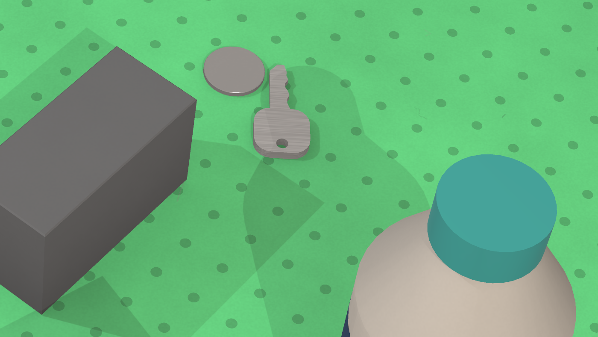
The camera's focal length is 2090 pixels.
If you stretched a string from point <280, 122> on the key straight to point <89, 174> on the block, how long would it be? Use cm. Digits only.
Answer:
9.1
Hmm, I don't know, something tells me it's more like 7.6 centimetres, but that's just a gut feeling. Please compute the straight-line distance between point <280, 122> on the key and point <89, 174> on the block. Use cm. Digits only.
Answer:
9.1
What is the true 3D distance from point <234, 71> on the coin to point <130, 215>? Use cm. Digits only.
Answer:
7.7
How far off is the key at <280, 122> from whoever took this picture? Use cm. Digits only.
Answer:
68.9
